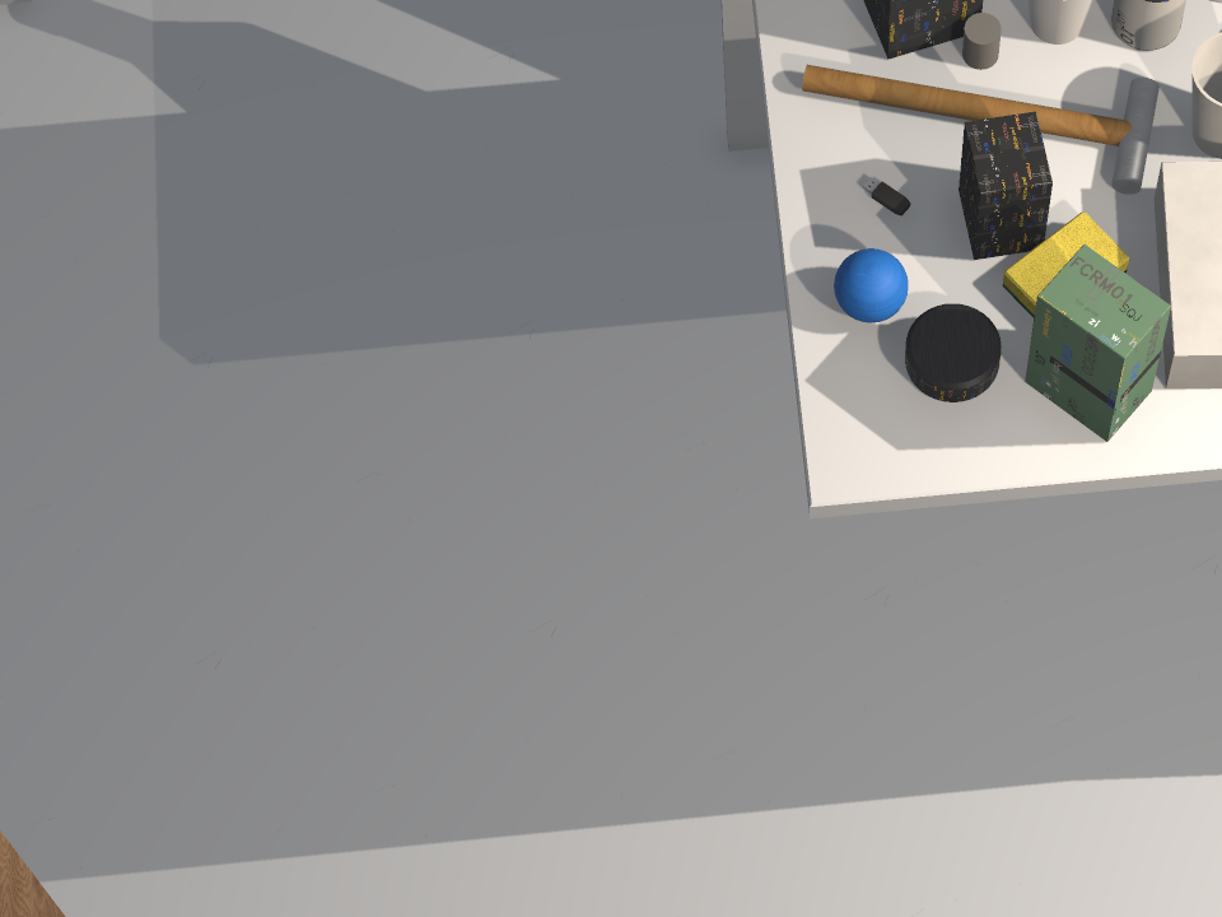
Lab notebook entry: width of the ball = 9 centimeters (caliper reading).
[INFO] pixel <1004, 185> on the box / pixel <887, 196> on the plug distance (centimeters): 23
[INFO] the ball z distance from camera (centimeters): 396
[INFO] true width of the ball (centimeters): 9
